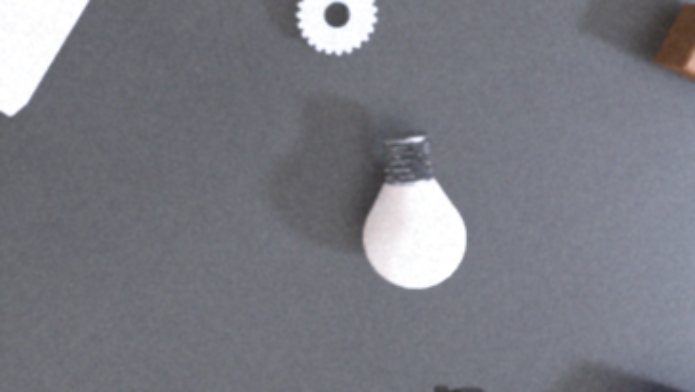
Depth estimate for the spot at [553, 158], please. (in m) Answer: 0.41 m
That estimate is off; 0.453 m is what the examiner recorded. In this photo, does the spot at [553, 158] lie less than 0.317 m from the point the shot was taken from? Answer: No
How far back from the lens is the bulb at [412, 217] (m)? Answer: 0.413 m
